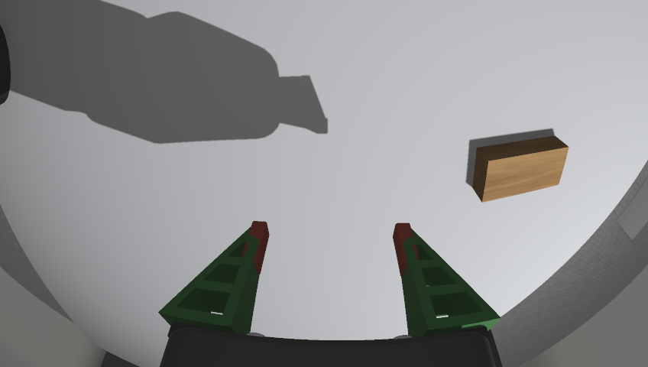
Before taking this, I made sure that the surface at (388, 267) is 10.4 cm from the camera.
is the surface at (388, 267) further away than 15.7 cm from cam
no
